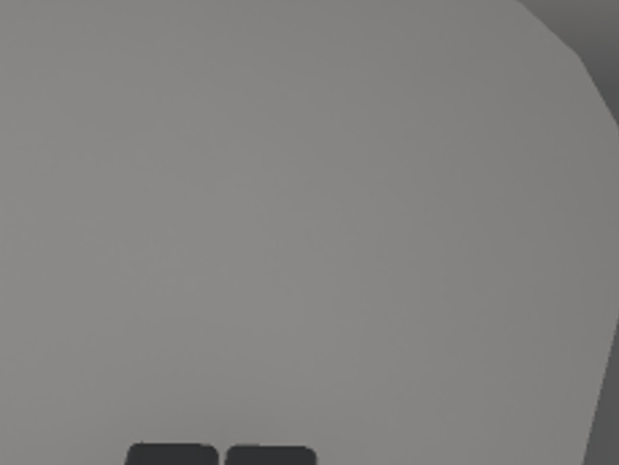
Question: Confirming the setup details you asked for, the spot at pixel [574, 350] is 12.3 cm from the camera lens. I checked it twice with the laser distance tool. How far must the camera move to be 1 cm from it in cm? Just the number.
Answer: 11.3

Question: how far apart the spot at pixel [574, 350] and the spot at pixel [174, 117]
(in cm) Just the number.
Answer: 5

